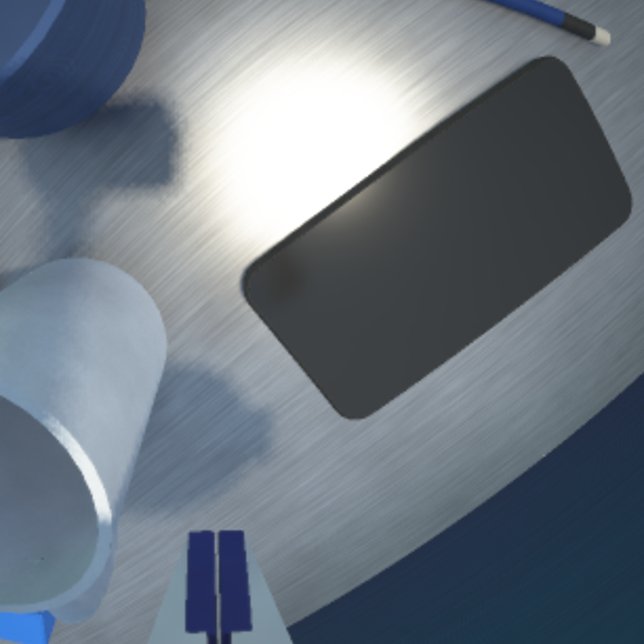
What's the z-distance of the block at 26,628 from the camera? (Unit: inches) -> Approximately 8 inches.
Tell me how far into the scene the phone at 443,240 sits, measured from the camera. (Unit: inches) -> Approximately 7.8 inches.
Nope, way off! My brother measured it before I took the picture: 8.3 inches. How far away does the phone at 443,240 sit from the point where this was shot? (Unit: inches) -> 8.3 inches.
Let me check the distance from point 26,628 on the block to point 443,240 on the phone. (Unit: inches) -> Approximately 10.8 inches.
